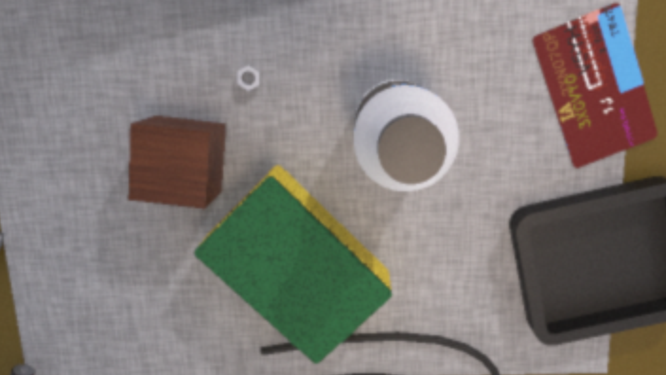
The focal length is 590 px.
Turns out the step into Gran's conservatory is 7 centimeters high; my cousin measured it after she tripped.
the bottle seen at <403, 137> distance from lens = 26 centimeters.
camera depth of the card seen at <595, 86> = 35 centimeters.
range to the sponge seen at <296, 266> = 34 centimeters.
